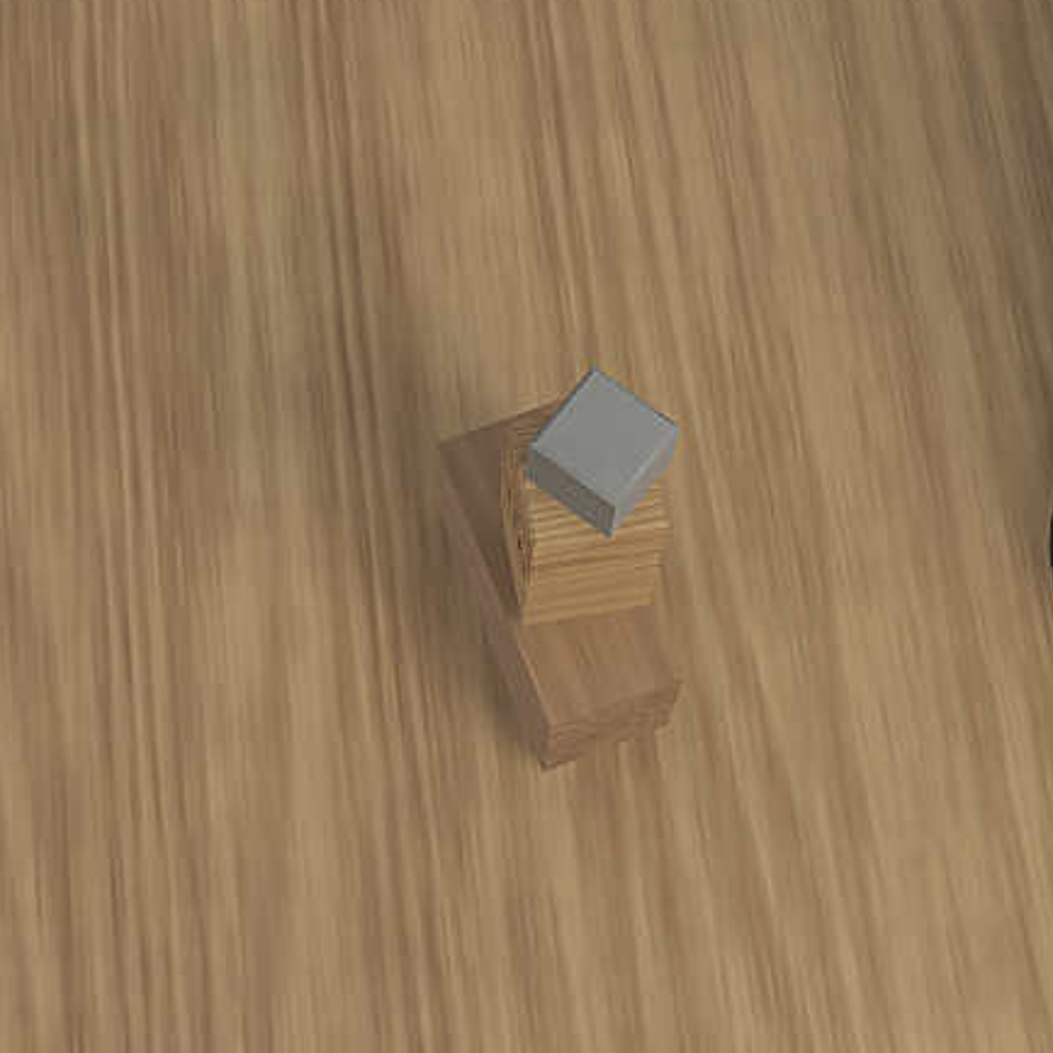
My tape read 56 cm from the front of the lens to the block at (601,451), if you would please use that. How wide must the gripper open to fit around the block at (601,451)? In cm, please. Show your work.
Depth = 56.0 cm (as stated)
Edge pixels: (553, 415), (649, 486)
Apparent size = √((649 - 553)² + (486 - 415)²) = 119 px
Focal length ≈ 2300 px
True size = depth · apparent size / focal length = 56.0 · 119 / 2300 = 2.9 cm
